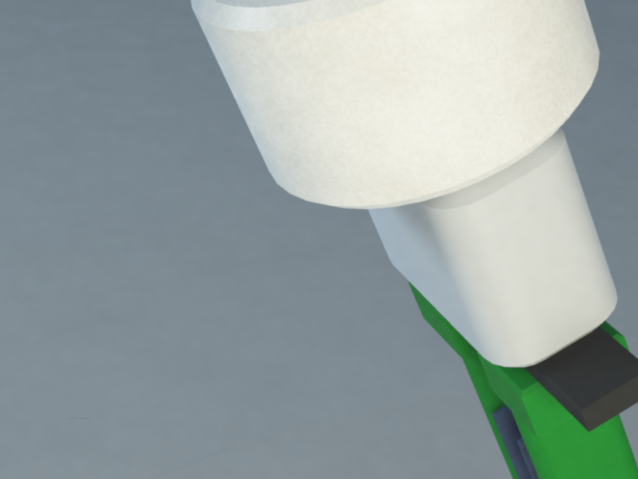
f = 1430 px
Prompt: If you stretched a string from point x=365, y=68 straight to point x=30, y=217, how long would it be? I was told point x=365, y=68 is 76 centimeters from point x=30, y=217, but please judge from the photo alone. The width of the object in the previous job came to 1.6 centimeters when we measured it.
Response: ~102.5 centimeters

